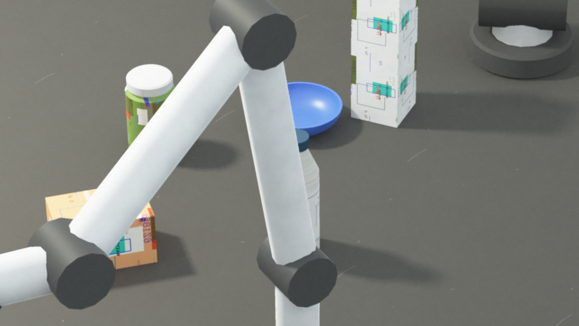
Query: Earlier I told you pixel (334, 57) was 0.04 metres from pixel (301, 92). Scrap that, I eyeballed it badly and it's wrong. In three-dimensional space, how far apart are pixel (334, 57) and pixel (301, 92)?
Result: 0.13 metres.
